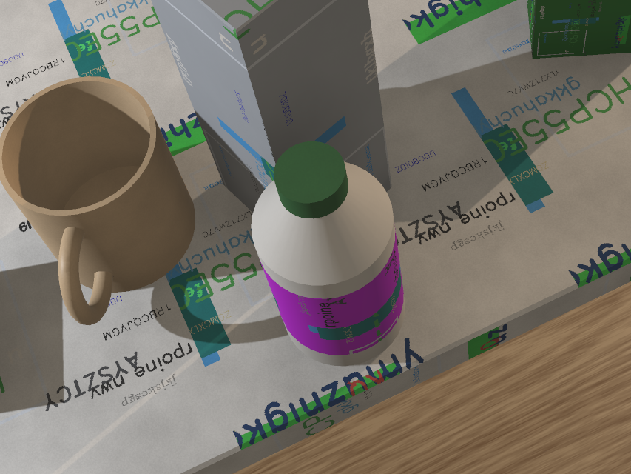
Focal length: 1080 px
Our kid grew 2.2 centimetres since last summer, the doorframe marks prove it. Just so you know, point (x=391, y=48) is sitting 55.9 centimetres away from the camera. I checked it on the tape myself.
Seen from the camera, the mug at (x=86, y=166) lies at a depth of 53.1 centimetres.
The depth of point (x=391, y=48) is 55.9 centimetres.
